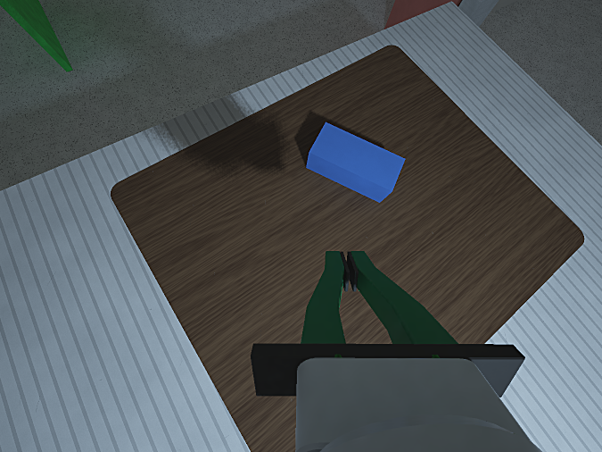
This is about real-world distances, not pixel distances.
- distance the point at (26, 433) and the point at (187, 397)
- 5.8 inches
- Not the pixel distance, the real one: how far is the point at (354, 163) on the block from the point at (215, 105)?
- 8.6 inches
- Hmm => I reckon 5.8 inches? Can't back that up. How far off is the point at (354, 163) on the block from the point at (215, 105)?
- 8.6 inches
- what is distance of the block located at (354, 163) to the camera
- 10.7 inches
